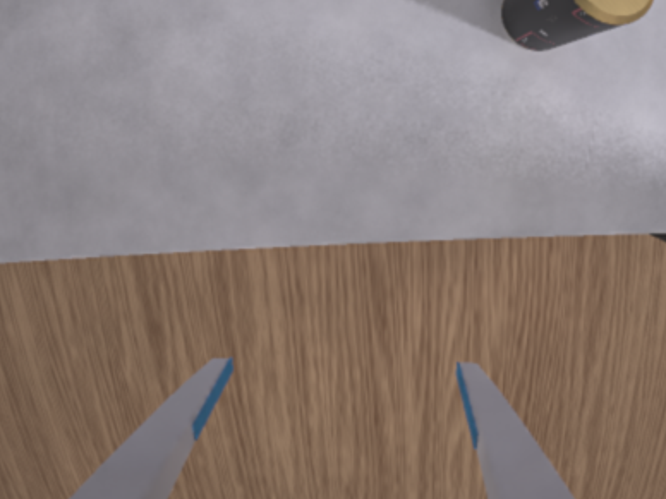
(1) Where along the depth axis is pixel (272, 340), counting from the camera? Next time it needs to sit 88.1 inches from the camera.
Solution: ~47.9 inches
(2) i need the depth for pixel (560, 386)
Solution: ~47.3 inches
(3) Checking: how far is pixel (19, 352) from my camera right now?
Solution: ~50.5 inches
